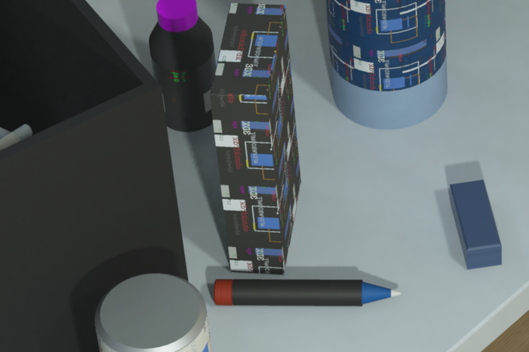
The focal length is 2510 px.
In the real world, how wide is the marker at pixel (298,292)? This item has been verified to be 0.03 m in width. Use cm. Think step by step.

Physical size = 3.0 cm (from the question)
No estimate is needed, so the answer is 3.0 cm.
